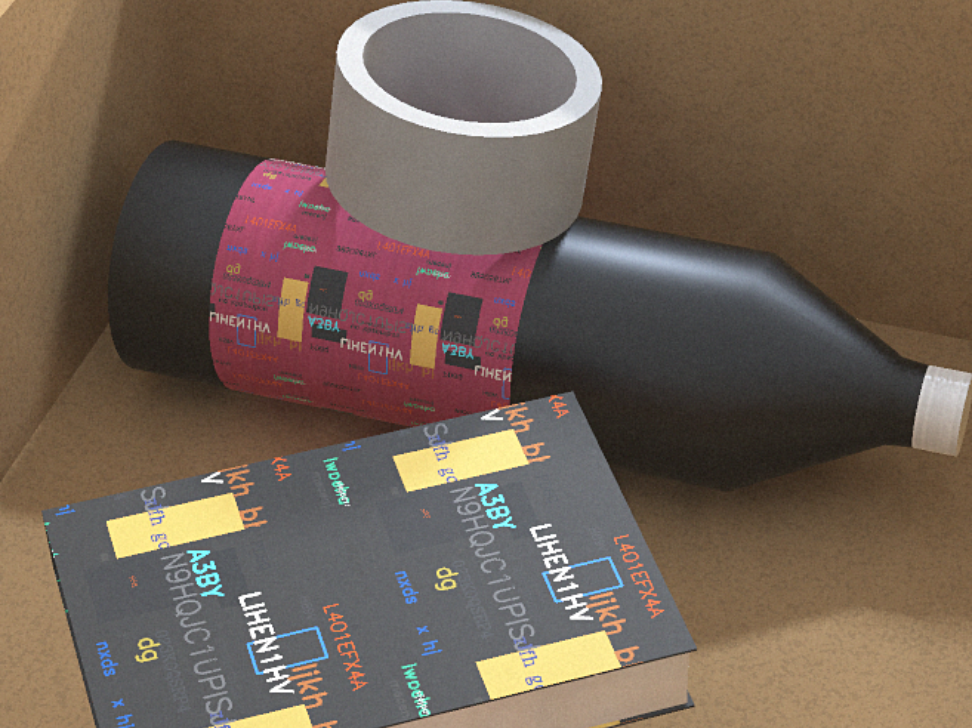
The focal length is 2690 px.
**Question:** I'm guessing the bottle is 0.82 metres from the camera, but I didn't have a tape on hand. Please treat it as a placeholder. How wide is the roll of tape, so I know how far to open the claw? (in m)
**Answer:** 0.092

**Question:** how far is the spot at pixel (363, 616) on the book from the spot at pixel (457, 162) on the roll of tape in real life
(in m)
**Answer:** 0.186

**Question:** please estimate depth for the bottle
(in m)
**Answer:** 0.947

